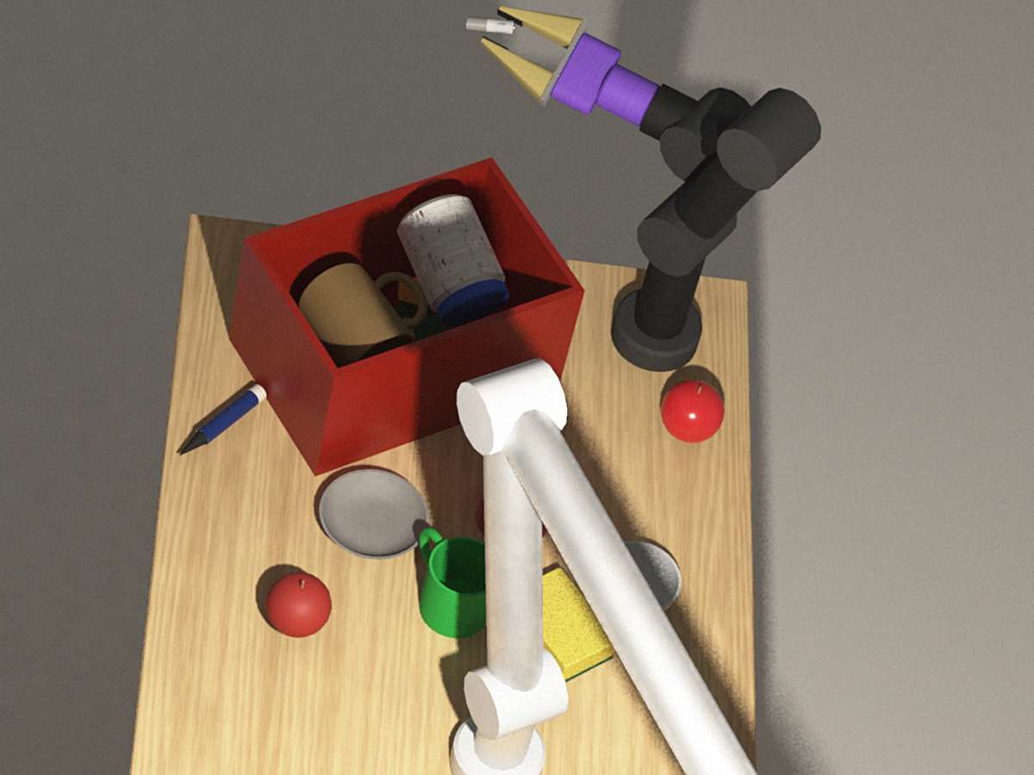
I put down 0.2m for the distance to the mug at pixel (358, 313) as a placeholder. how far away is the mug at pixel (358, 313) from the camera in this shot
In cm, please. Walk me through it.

True size ≈ 12.1 cm
Endpoints: (311, 326), (420, 288)
Size in the image = √((420 - 311)² + (326 - 288)²) = 115 px
Focal length ≈ 3680 px
Depth = focal length × true size / size in the image = 3680 × 12.1 / 115 = 387.2 cm
